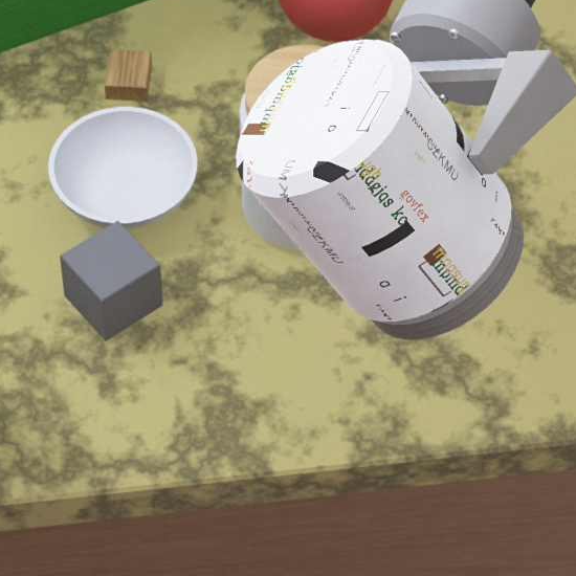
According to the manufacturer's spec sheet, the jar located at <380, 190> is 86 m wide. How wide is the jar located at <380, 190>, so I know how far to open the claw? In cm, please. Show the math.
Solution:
86 m can't be right, so I'll go by the picture.
Distance from the camera ≈ 116.1 cm
Edges: (305, 254), (461, 129)
Size in pixels = √((461 − 305)² + (254 − 129)²) = 200 px
Focal length ≈ 2710 px
Real size = distance from the camera × size in pixels / focal length = 116.1 × 200 / 2710 = 8.6 cm
